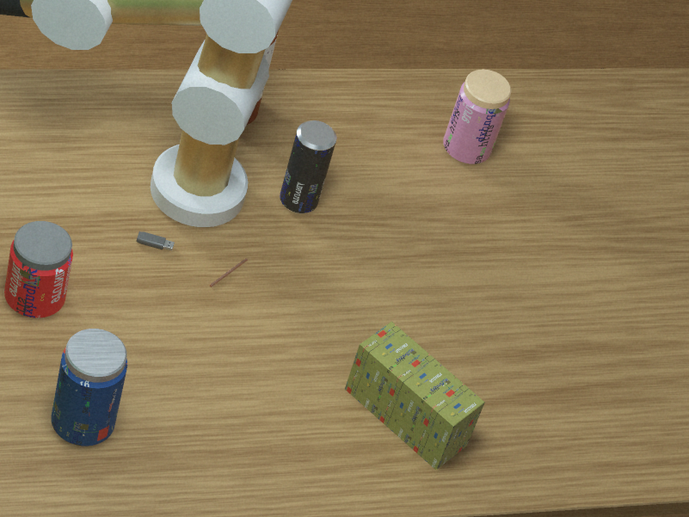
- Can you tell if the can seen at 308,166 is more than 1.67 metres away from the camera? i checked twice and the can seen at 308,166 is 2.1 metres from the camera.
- yes
